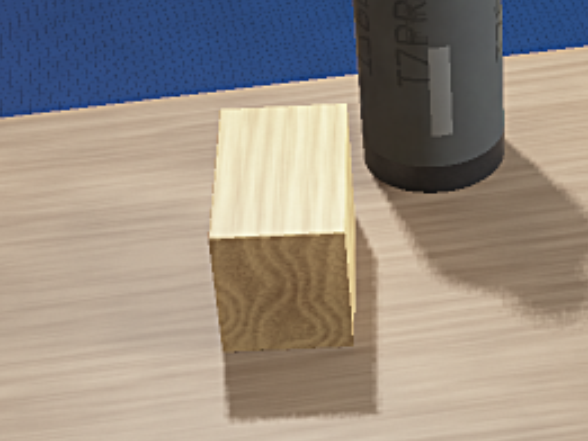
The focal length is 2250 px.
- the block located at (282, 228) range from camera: 0.933 metres
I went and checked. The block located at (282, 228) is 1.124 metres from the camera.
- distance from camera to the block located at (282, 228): 1.124 metres
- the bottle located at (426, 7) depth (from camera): 1.194 metres
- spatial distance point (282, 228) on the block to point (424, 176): 0.159 metres
